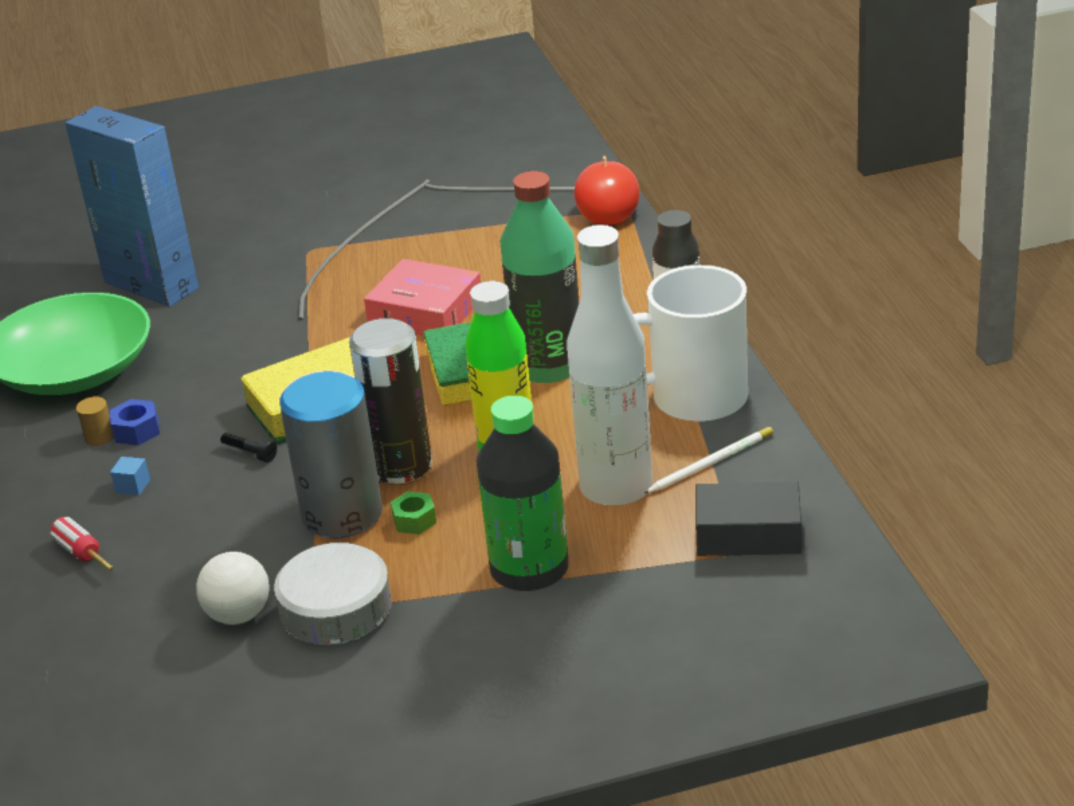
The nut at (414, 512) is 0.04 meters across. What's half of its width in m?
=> 0.02 meters
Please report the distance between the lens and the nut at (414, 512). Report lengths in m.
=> about 1.89 meters
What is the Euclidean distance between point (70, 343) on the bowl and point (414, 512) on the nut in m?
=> about 0.58 meters
